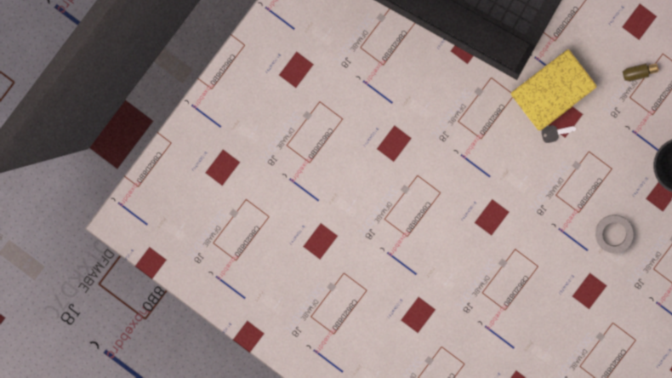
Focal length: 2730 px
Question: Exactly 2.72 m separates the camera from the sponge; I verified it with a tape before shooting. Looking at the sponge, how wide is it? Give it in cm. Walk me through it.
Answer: Depth = 272.0 cm (as stated)
Endpoints: (538, 70), (567, 108)
Apparent span = √((567 − 538)² + (108 − 70)²) = 48 px
Actual span = depth × apparent span / focal length = 272.0 × 48 / 2730 = 4.8 cm
